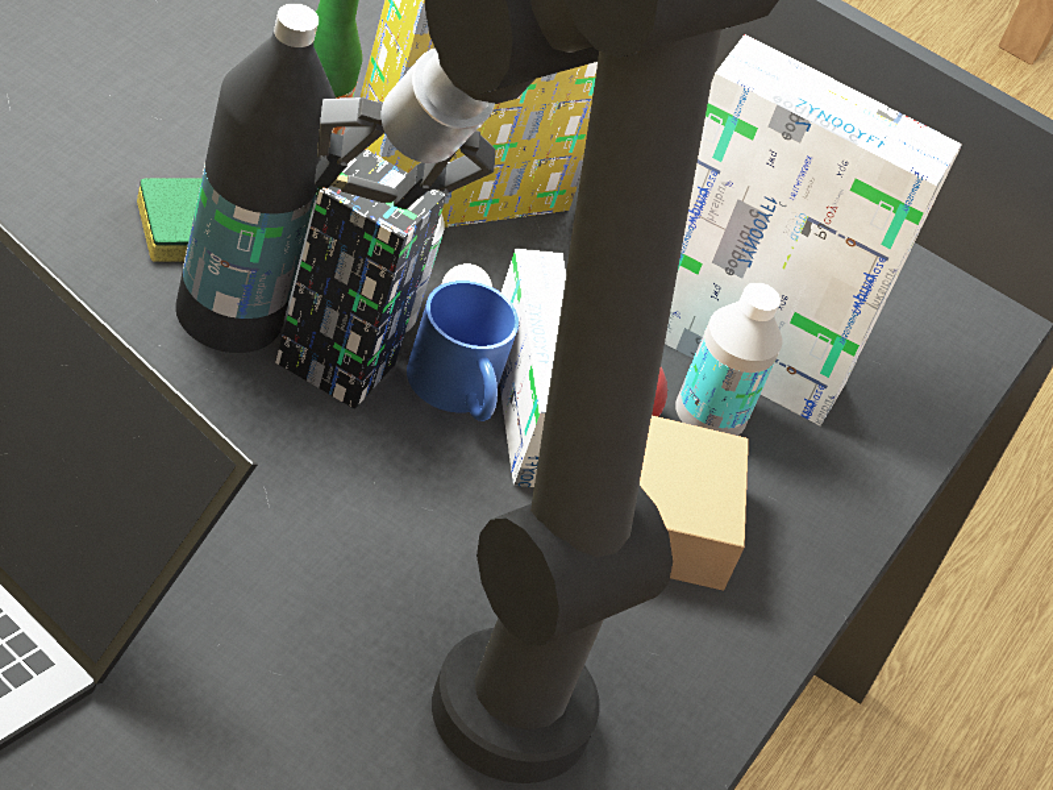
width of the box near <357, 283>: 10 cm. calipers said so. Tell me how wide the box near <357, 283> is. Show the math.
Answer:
Real size ≈ 10.0 cm (as stated)
There's nothing to calculate: the width is 10.0 cm.
